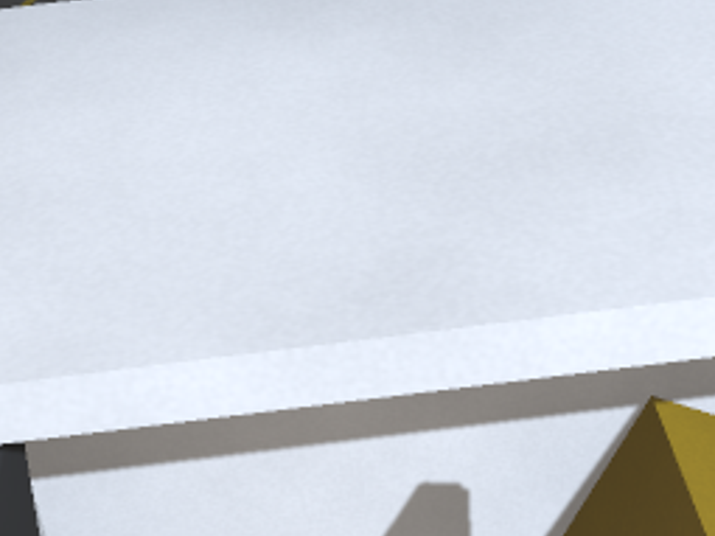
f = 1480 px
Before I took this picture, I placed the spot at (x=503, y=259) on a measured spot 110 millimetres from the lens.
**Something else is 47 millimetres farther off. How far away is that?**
Going by the figure you gave, it's 157 millimetres.

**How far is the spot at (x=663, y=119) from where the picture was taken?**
The camera depth at the spot at (x=663, y=119) is 126 millimetres.

